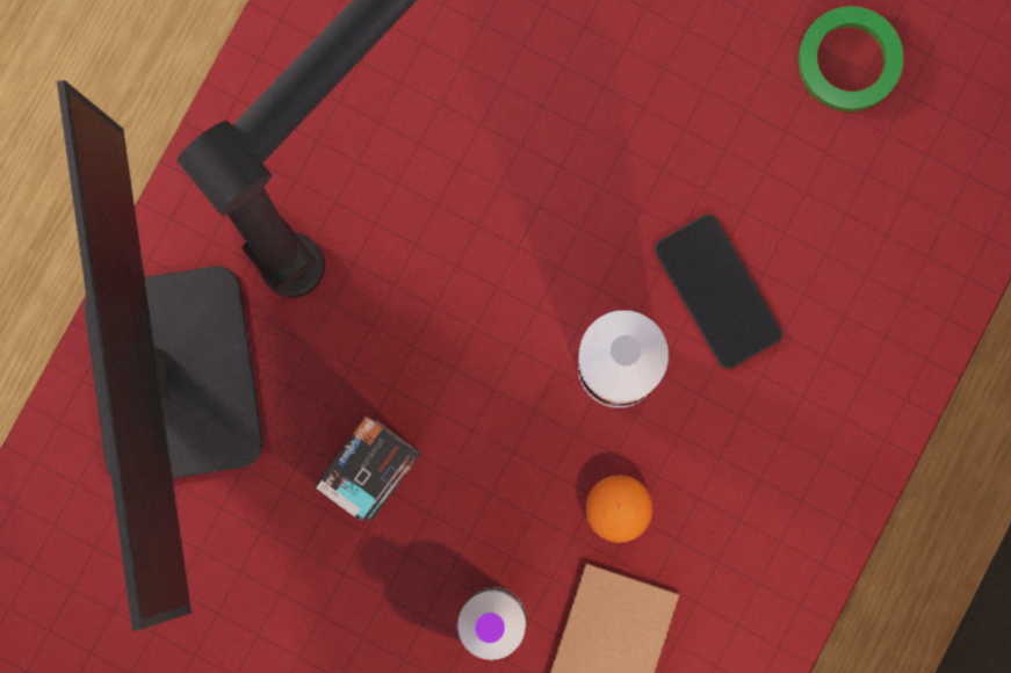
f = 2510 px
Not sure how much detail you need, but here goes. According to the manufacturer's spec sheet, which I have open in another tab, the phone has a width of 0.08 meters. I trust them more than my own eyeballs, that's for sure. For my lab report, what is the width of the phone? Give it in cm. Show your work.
Actual span ≈ 8.0 cm (from the question)
No estimate is needed, so the answer is 8.0 cm.
